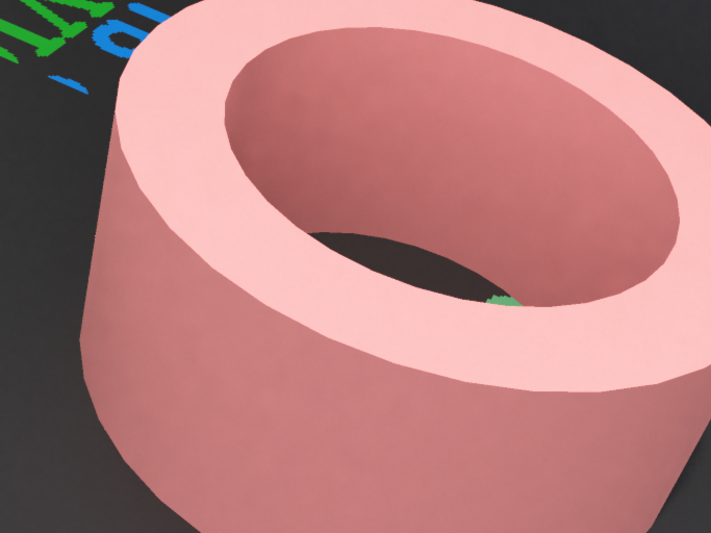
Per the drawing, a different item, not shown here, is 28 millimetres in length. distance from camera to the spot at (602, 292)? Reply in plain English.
260 millimetres.

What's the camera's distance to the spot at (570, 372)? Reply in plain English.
It's about 193 millimetres away.

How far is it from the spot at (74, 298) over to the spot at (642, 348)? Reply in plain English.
roughly 105 millimetres

